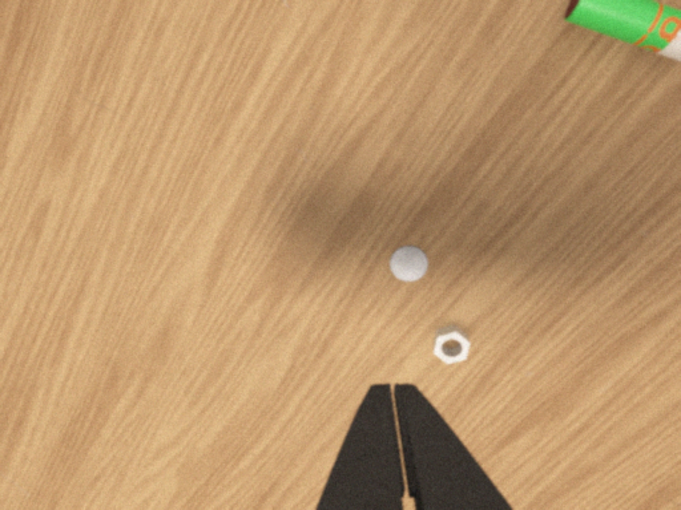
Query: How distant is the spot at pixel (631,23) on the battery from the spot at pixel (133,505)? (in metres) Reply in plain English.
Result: Looks like 0.386 m.
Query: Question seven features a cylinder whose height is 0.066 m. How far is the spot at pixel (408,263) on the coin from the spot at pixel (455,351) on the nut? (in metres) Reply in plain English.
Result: ~0.053 m
